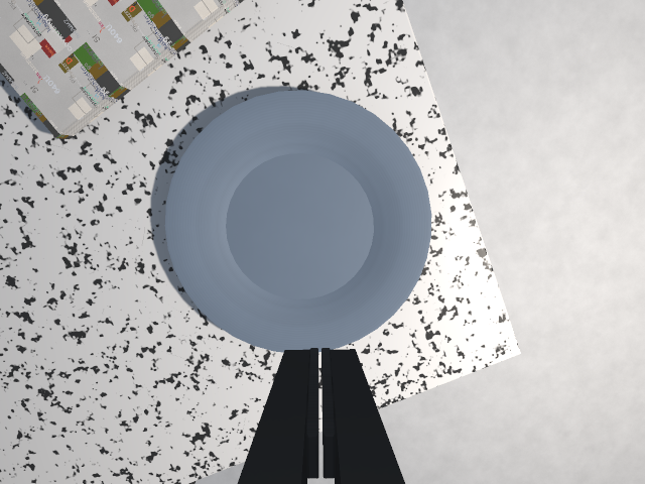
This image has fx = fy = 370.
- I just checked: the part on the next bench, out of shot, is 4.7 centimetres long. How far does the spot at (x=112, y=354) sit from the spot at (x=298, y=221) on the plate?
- 22.1 centimetres
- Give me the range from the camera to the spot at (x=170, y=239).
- 32 centimetres
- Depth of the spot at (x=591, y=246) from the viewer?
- 97.7 centimetres
